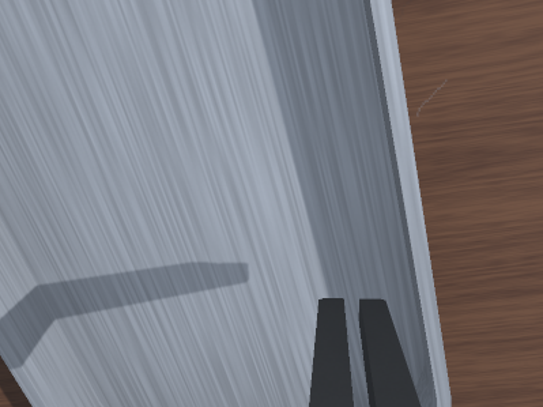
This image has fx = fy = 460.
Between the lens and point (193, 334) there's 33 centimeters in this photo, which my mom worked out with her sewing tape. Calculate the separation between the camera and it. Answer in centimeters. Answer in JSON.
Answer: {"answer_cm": 33}
